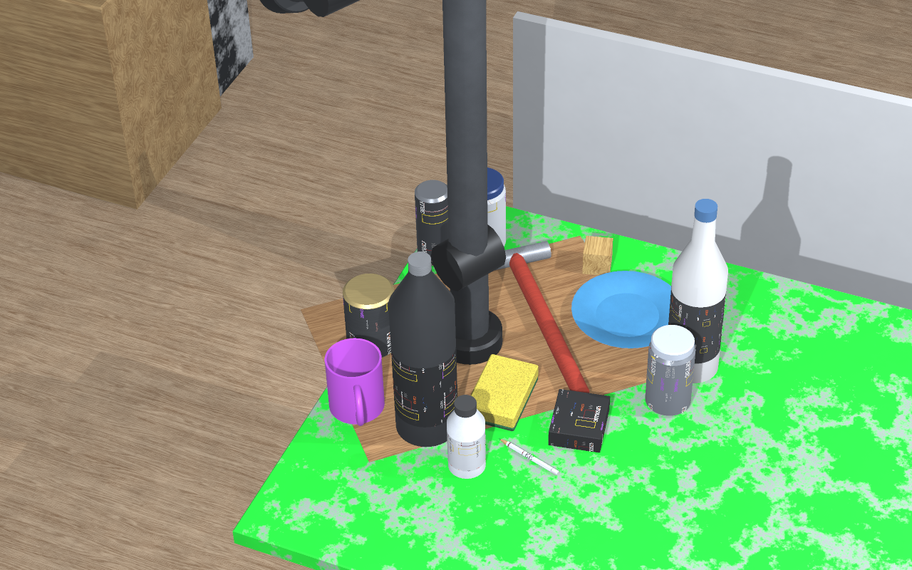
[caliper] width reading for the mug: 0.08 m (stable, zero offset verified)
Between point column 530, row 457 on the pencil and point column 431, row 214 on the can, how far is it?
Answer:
0.44 m
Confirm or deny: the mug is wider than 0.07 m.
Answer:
yes
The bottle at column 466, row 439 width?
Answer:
0.05 m
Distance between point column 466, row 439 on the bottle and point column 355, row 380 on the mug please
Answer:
0.19 m
